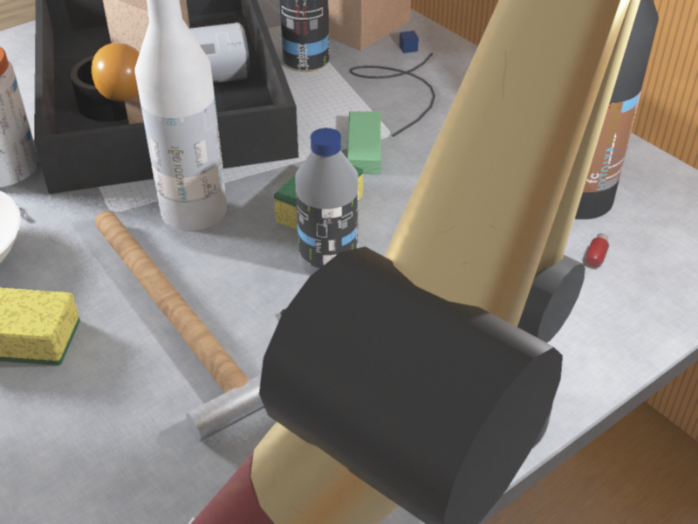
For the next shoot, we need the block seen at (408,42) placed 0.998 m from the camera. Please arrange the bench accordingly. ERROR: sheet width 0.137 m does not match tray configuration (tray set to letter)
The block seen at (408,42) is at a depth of 1.315 m.
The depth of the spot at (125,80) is 1.105 m.
